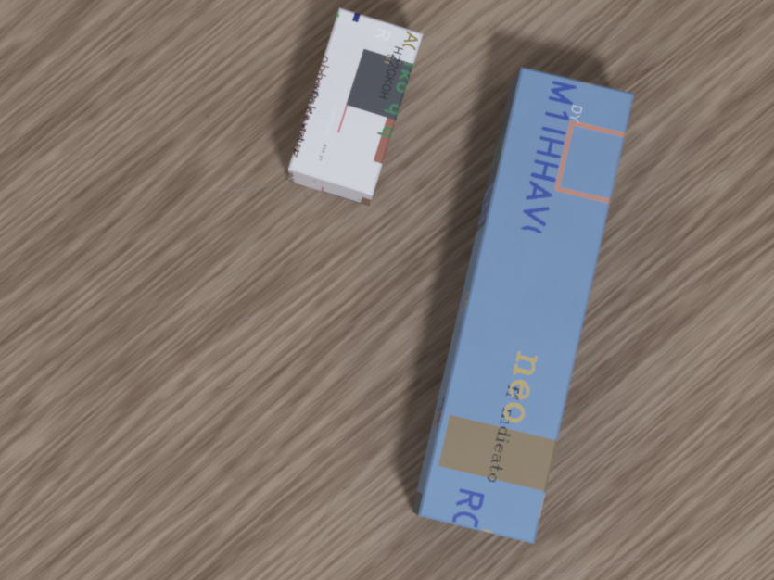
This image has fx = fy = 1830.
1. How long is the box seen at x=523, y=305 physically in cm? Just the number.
17.4
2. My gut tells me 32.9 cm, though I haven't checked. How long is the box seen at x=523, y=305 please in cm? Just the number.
17.4
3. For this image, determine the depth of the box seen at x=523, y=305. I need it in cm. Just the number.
68.8
